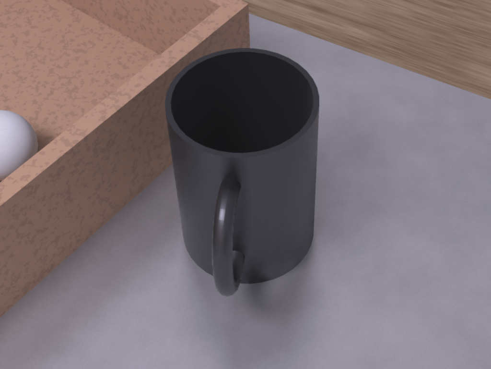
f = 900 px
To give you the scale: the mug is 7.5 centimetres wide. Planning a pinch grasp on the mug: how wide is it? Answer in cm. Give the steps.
True size = 7.5 cm (given)
So the width is 7.5 cm.
